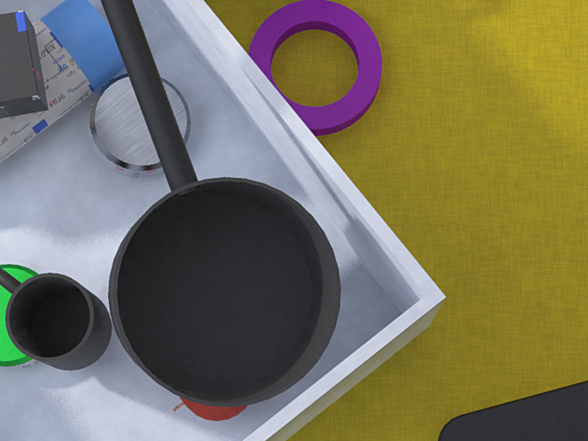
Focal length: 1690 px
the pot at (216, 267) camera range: 1.34 m
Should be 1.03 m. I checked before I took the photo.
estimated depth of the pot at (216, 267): 1.03 m
